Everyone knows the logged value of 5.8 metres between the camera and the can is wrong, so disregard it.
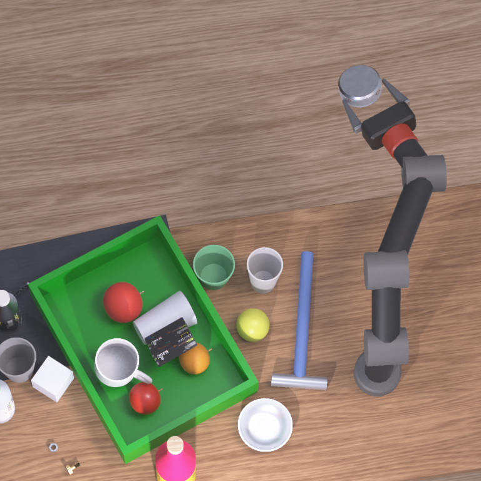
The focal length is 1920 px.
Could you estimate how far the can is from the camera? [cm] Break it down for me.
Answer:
Physical size ≈ 8.3 cm
Endpoints: (339, 88), (381, 83)
Apparent size = √((381 - 339)² + (88 - 83)²) = 42 px
Distance from the camera = focal length · physical size / apparent size = 1920 · 8.3 / 42 = 379.4 cm
